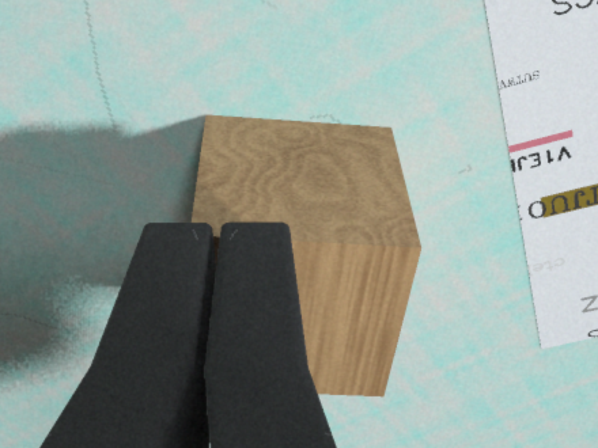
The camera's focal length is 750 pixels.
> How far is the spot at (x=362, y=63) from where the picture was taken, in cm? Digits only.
12.2
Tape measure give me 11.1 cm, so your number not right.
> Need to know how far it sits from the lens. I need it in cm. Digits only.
11.1
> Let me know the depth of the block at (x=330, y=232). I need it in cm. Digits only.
9.6
